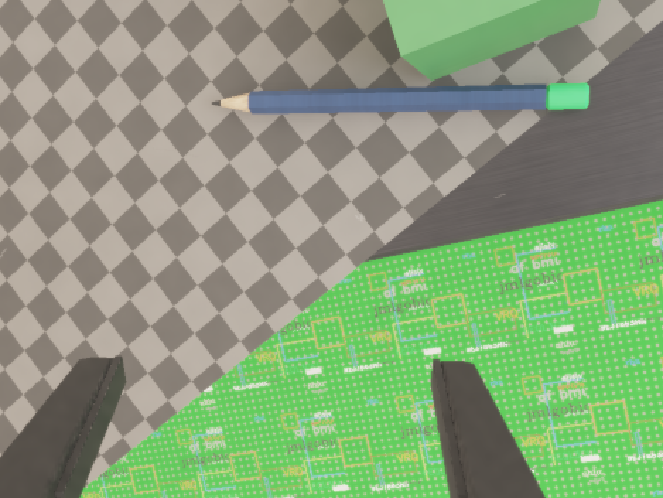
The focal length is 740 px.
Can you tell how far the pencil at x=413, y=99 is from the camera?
Approximately 9.8 in.
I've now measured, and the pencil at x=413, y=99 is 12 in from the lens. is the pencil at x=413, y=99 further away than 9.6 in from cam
Yes.
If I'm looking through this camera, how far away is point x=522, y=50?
Approximately 11.8 in.
